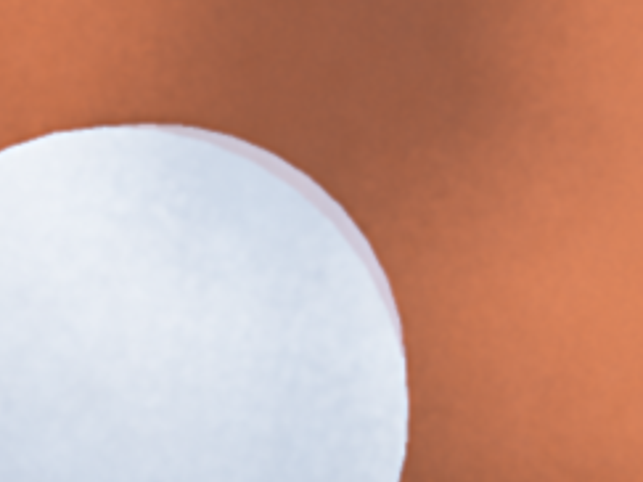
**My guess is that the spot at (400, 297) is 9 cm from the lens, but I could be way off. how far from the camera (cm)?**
about 12.2 cm

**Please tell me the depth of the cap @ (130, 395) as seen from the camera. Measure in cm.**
about 10.7 cm

